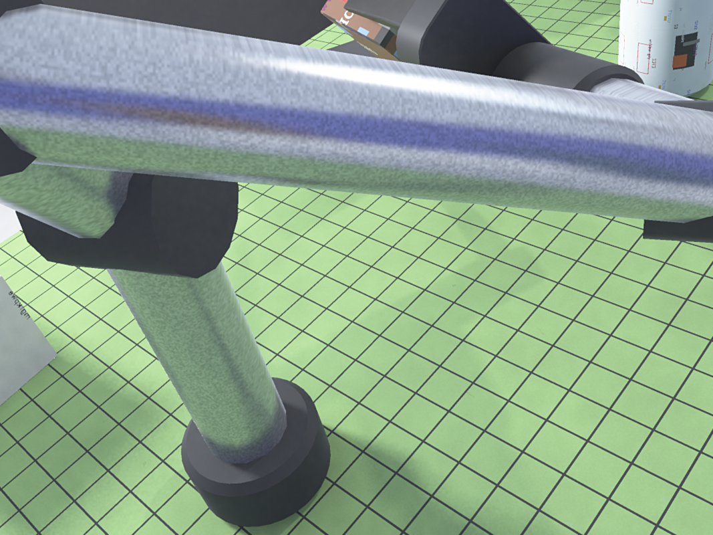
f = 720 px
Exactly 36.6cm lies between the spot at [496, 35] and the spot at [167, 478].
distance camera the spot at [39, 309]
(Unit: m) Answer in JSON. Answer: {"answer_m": 0.658}
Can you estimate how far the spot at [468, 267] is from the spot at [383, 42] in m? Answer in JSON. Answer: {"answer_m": 0.205}
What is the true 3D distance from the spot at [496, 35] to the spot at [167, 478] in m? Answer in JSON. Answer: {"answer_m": 0.366}
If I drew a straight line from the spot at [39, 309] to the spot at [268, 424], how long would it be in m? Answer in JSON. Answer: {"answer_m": 0.337}
